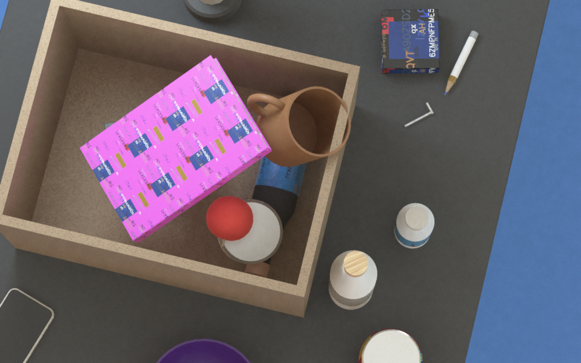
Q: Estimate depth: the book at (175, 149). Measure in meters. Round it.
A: Looks like 2.5 metres.
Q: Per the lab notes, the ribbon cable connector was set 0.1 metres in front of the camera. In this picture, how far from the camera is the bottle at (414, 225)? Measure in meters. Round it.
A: It's about 2.5 metres away.
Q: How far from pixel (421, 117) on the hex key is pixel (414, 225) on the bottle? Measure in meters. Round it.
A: Straight line: 0.2 metres.
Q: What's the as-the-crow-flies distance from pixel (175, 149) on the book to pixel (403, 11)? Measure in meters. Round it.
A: Estimated: 0.4 metres.
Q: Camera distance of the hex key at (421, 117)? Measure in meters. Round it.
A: 2.7 metres.
